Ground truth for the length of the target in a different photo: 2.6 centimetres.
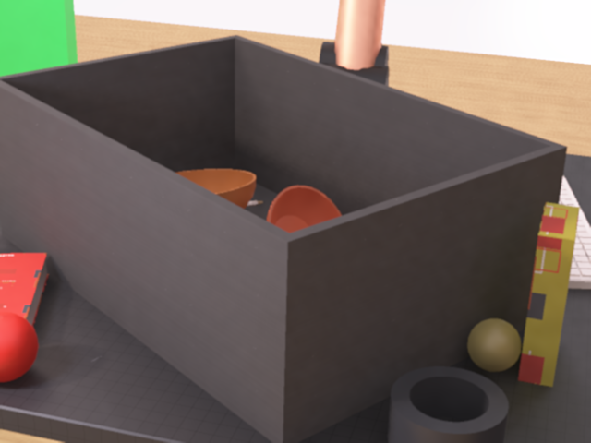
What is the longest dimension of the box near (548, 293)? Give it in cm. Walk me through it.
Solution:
Distance ≈ 106.7 cm
Edge pixels: (536, 383), (561, 205)
Size in pixels = √((561 - 536)² + (383 - 205)²) = 180 px
Focal length ≈ 1010 px
True size = distance · size in pixels / focal length = 106.7 · 180 / 1010 = 19.0 cm
